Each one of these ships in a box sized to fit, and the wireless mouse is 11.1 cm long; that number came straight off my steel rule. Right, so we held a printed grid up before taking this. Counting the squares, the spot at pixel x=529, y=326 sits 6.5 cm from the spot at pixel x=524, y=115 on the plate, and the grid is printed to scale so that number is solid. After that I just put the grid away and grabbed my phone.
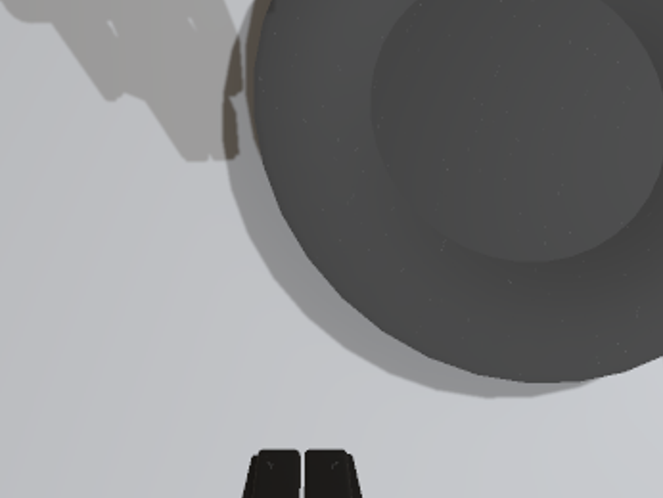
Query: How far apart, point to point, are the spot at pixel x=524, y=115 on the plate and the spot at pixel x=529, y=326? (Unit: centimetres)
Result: 6.5 cm
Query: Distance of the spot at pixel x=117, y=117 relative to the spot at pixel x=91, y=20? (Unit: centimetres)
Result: Around 3.1 cm
